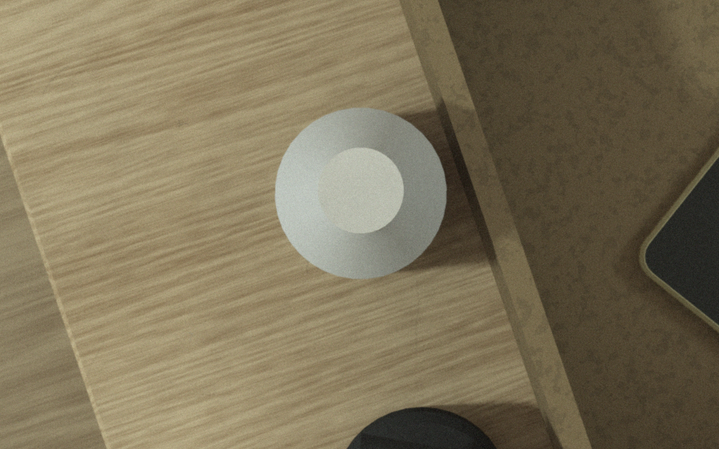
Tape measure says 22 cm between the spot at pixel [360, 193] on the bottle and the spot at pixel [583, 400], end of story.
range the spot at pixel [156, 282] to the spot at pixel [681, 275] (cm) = 26
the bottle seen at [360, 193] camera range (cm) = 98
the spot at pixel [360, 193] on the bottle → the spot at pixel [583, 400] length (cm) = 22
